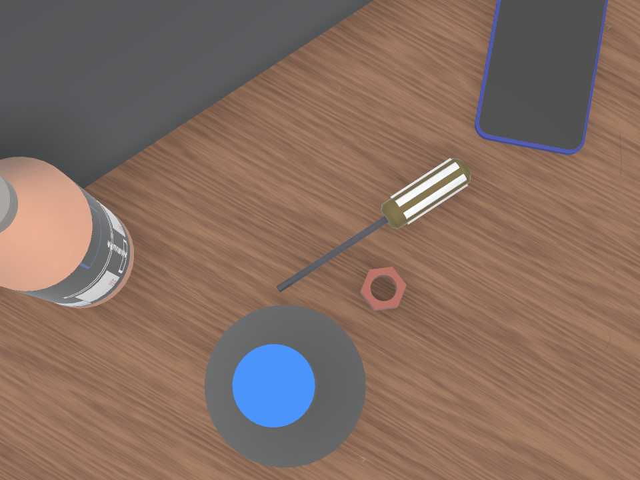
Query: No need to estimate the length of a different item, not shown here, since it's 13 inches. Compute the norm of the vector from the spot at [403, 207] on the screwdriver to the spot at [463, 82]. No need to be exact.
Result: Around 4 inches, point to point.
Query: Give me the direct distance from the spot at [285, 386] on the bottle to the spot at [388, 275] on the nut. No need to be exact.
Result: Roughly 12 inches in a straight line.
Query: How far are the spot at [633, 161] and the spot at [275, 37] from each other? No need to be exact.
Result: Around 10 inches.
